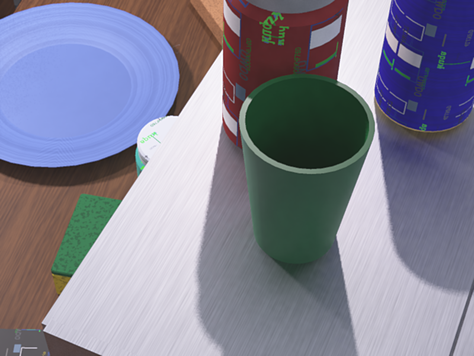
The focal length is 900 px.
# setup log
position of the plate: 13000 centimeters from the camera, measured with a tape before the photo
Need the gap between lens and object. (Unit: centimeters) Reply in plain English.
It looks closer to 102.3 centimeters, so I'd double-check that 13000 centimeters.
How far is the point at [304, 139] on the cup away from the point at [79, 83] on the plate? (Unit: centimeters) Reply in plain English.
It's about 56.1 centimeters.
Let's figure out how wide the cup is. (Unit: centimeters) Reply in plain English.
6.4 centimeters or so.
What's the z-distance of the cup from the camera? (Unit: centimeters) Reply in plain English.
Somewhere near 51.3 centimeters.
